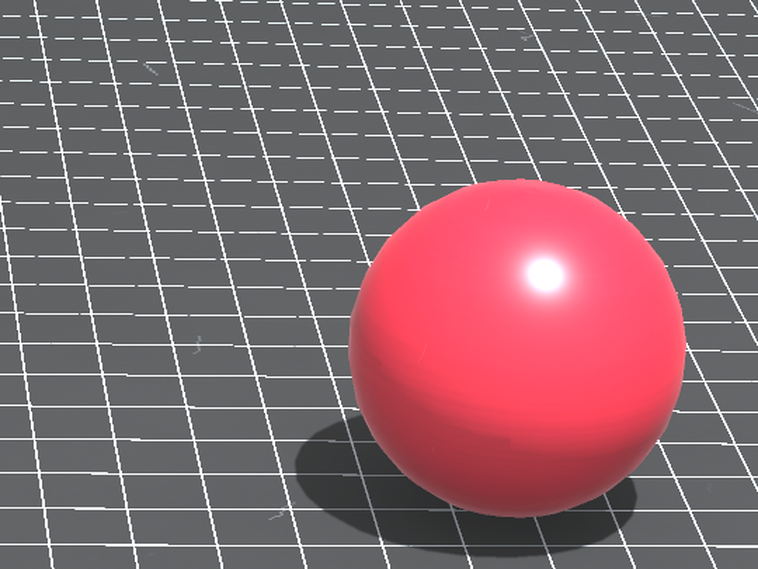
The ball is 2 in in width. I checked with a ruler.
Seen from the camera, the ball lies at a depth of 25 in.
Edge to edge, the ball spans 2 in.
